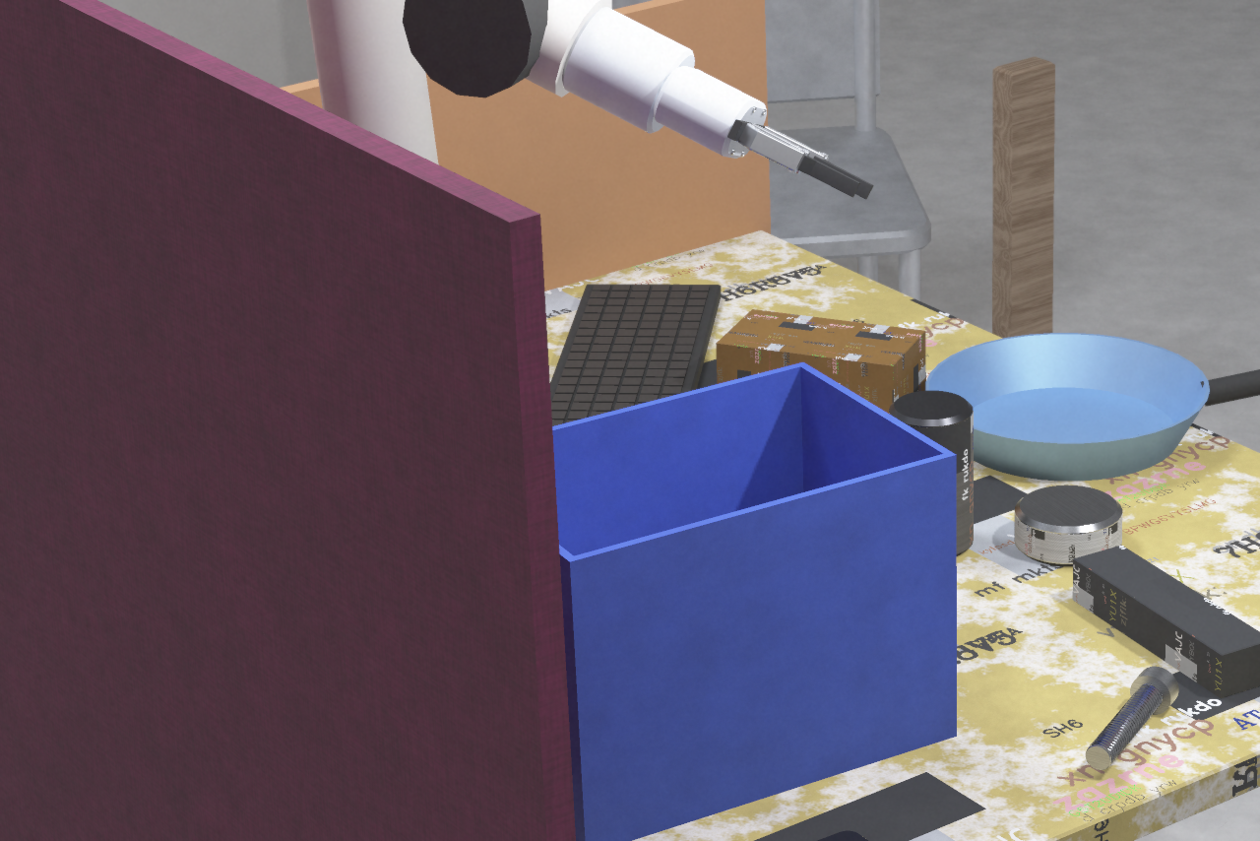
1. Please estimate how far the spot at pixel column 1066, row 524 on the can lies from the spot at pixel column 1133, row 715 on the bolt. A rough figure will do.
0.3 m
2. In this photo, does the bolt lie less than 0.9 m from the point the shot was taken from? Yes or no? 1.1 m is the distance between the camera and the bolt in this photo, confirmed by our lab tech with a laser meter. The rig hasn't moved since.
no
